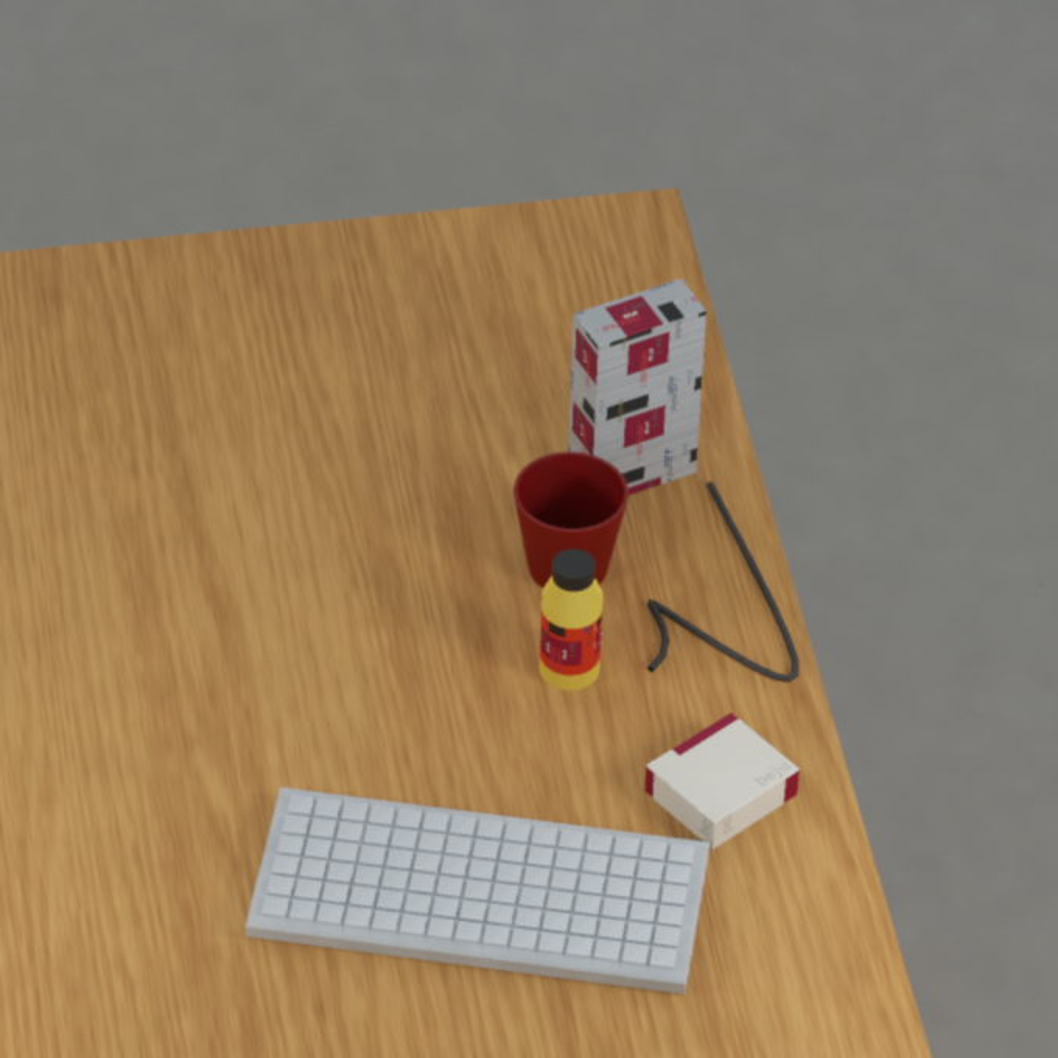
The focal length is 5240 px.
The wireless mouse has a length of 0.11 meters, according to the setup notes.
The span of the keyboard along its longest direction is 0.3 meters.
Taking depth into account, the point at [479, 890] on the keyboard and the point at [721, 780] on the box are 0.19 meters apart.
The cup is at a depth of 3.83 meters.
